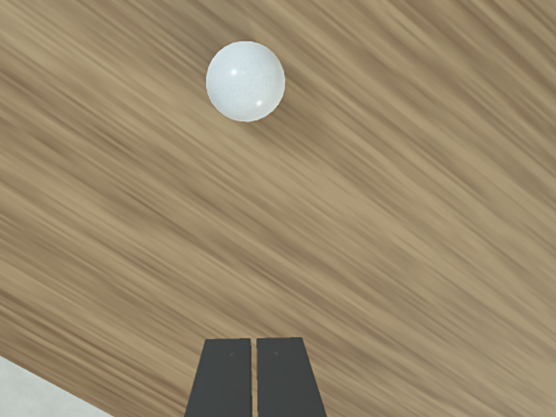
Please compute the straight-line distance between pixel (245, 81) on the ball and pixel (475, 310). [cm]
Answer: approximately 21.7 cm
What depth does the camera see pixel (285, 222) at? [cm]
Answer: approximately 35.1 cm
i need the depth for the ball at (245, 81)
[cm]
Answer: approximately 27.7 cm
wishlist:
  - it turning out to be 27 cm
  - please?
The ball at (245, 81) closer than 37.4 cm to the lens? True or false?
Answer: true
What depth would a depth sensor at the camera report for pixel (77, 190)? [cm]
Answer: approximately 33.4 cm
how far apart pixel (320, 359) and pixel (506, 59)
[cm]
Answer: approximately 21.5 cm
